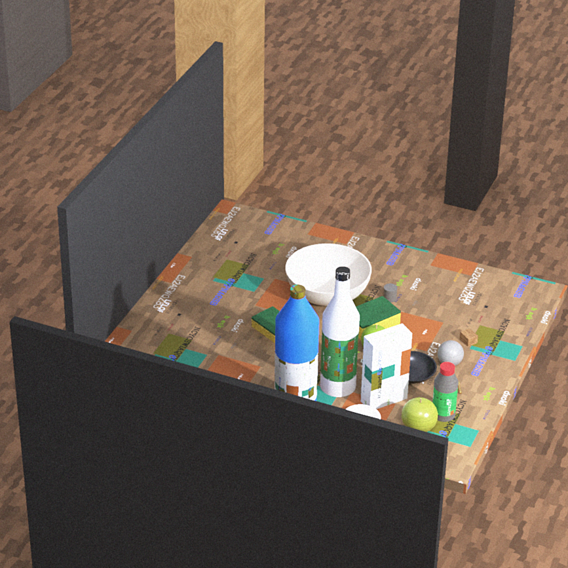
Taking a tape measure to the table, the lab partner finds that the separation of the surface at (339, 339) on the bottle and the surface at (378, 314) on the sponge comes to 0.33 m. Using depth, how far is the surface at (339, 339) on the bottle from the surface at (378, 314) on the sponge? 0.33 m
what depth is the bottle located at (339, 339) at 4.43 m
